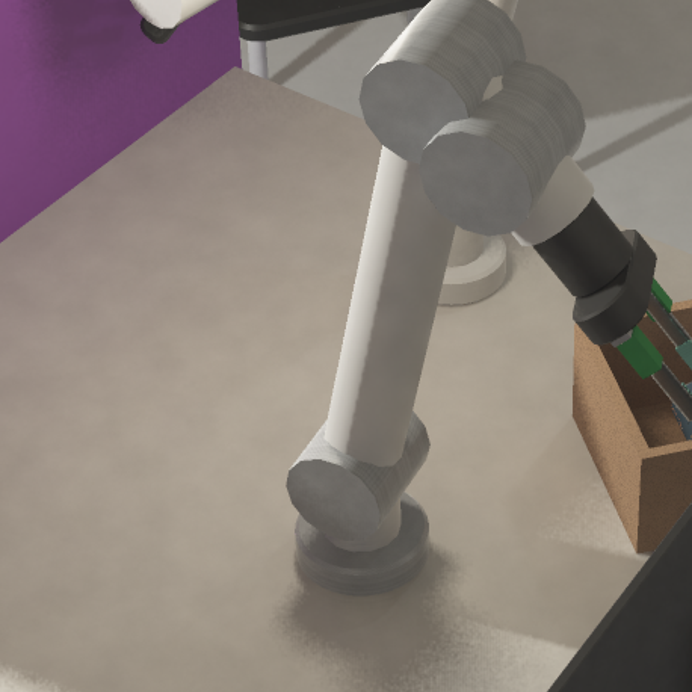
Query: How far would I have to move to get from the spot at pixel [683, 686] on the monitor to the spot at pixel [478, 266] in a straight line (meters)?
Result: They're about 0.81m apart.
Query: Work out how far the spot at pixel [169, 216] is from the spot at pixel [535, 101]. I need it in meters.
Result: roughly 0.9m
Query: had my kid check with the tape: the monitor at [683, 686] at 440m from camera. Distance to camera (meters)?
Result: About 1.98m, going by the photo. Is 440m a typo?
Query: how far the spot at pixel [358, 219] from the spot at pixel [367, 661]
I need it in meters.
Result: Roughly 0.64m in a straight line.
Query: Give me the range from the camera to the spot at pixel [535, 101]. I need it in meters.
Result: I'd say 2.01m.
